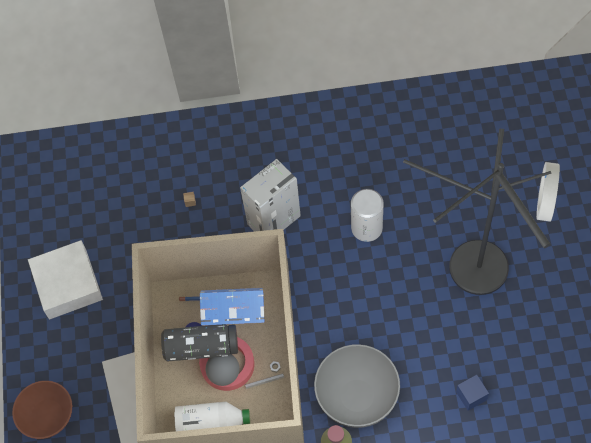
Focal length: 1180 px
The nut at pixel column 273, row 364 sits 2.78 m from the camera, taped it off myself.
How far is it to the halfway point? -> 1.39 m
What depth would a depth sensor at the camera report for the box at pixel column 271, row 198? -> 2.76 m
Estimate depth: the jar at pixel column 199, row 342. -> 2.65 m
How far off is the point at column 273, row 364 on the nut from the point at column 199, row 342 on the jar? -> 0.22 m
